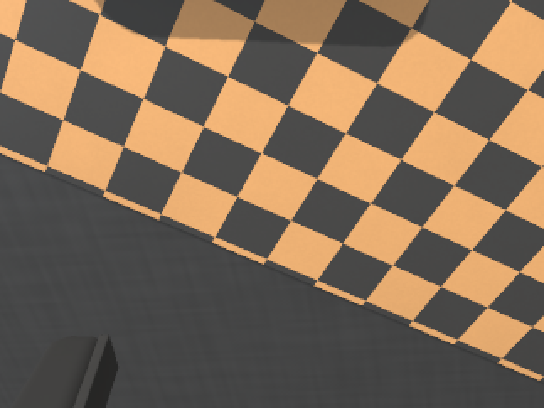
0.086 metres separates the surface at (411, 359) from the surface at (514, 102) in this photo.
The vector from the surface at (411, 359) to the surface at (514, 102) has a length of 0.086 metres.
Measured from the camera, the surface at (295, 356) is 0.22 metres away.
